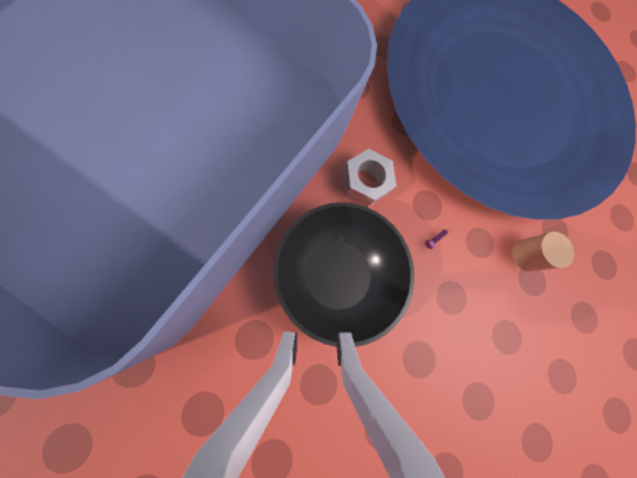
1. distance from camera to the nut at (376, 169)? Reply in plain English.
Somewhere near 25.4 cm.
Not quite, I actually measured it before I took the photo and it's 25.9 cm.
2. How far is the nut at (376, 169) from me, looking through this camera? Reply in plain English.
The depth is 25.9 cm.
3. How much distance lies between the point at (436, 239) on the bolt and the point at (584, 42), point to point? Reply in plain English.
I get 29.4 cm.
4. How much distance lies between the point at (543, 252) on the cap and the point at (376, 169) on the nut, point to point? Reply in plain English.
Straight line: 15.2 cm.
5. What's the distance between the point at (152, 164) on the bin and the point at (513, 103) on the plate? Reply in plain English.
I get 34.9 cm.
